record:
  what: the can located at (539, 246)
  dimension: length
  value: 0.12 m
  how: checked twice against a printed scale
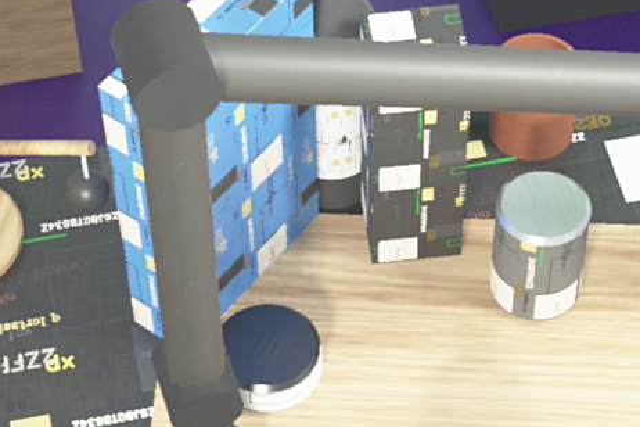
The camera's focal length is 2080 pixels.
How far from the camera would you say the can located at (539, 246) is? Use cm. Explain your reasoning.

Physical size = 12.0 cm, as given
Opposite edges: (529, 321), (547, 172)
Size in the image = sqrt((547 - 529)^2 + (321 - 172)^2) = 150 px
Depth = focal length * physical size / size in the image = 2080 * 12.0 / 150 = 166.4 cm
